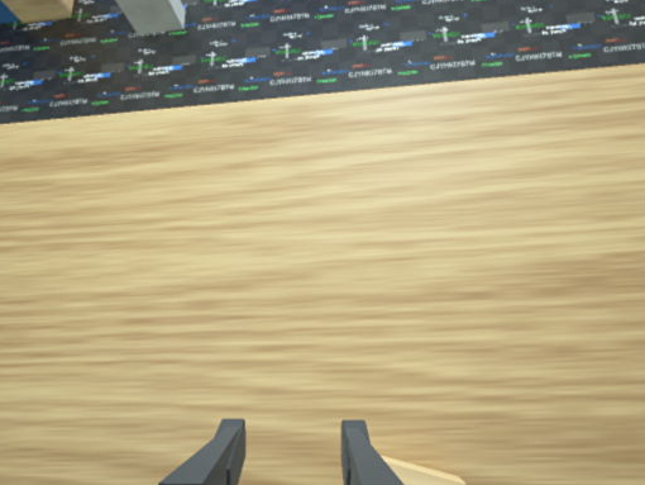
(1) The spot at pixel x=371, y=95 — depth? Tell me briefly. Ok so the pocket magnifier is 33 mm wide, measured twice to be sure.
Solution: Relative to the camera, the spot at pixel x=371, y=95 sits at a depth of 278 mm.
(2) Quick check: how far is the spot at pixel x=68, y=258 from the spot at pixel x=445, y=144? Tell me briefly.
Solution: The spot at pixel x=68, y=258 and the spot at pixel x=445, y=144 are 233 mm apart.
